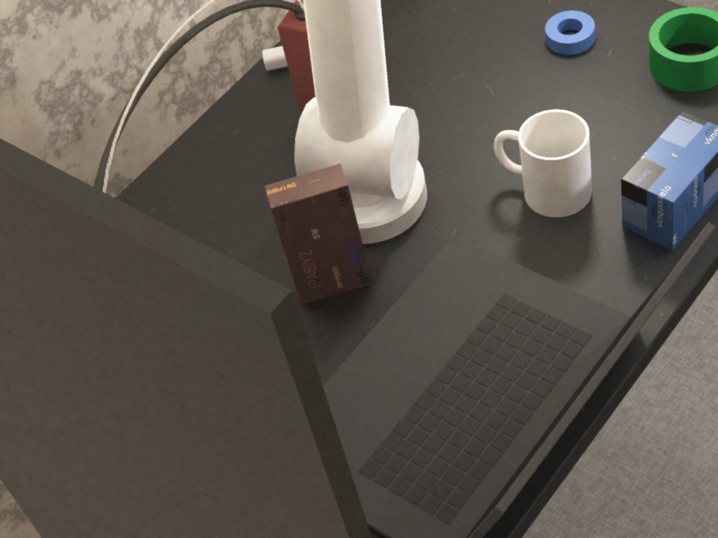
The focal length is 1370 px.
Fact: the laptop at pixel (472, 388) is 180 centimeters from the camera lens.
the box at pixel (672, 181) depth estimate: 186 centimeters
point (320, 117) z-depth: 192 centimeters
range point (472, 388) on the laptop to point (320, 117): 44 centimeters
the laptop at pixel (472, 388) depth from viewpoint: 180 centimeters
